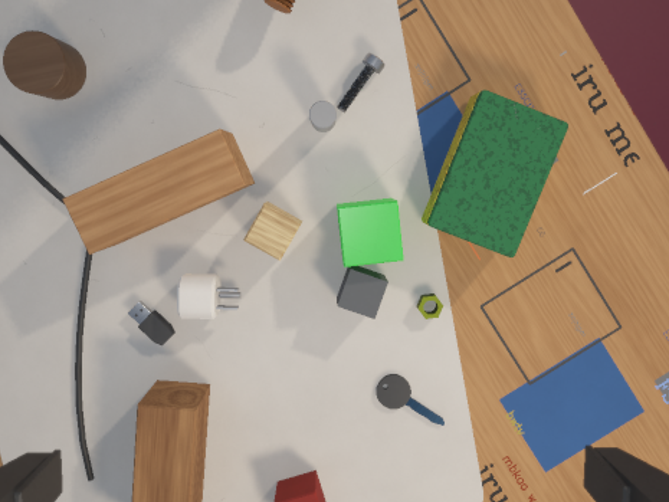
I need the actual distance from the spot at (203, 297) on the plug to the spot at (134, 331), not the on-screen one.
2.8 inches

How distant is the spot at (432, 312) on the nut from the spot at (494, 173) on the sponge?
4.3 inches

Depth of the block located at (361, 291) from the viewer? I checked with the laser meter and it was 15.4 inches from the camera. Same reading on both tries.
15.4 inches

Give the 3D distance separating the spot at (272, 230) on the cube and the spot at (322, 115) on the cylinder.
3.3 inches

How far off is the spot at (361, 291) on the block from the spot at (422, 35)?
7.3 inches

